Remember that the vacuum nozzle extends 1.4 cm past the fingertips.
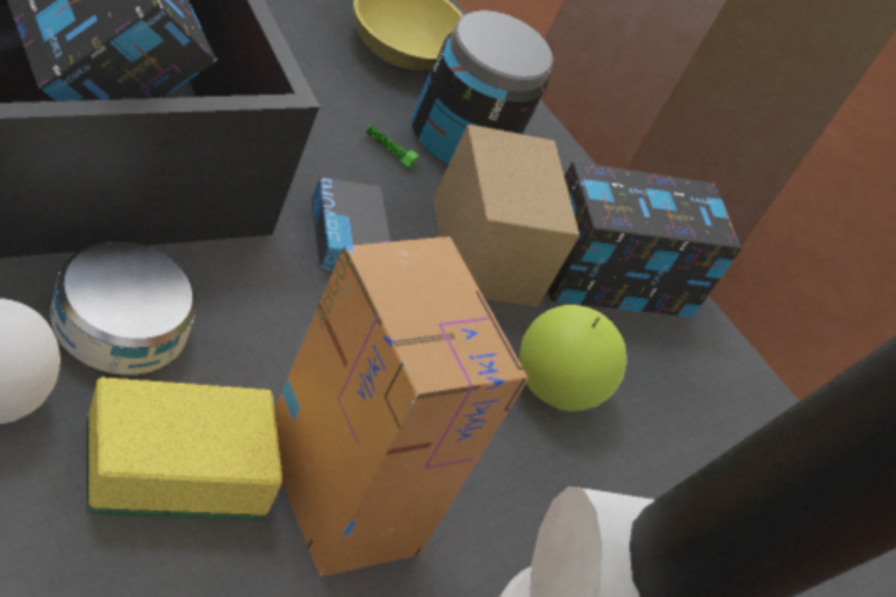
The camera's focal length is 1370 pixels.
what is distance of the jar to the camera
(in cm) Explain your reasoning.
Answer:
Actual span ≈ 8.3 cm
Opposite edges: (432, 66), (531, 116)
Apparent span = √((531 - 432)² + (116 - 66)²) = 111 px
Depth = focal length · actual span / apparent span = 1370 · 8.3 / 111 = 102.4 cm
